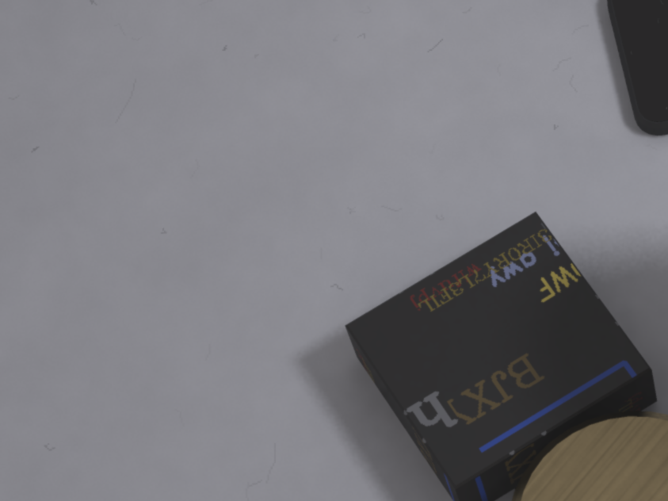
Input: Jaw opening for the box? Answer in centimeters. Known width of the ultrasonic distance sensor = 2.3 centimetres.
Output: The width across the box works out to 8.2 centimetres.
